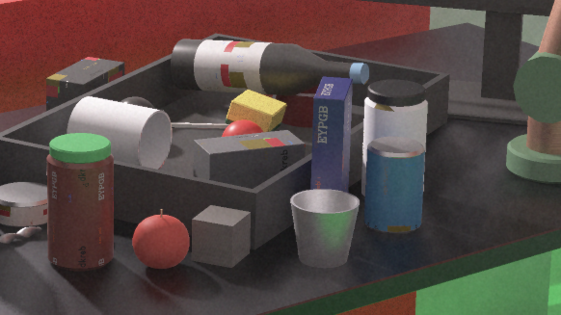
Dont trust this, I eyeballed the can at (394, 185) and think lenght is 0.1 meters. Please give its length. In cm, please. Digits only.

12

